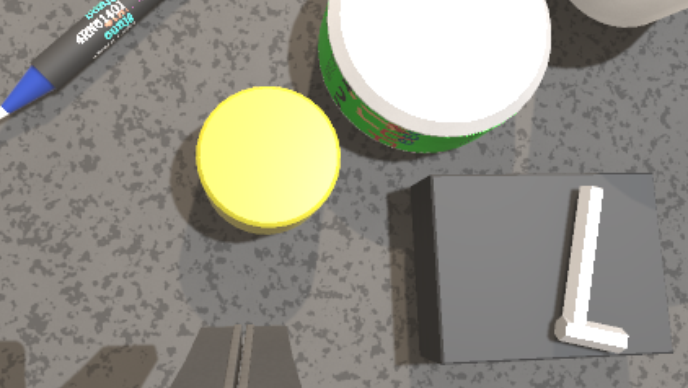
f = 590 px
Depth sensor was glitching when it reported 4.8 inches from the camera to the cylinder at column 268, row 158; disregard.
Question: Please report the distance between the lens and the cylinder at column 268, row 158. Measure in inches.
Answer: 7.9 inches.

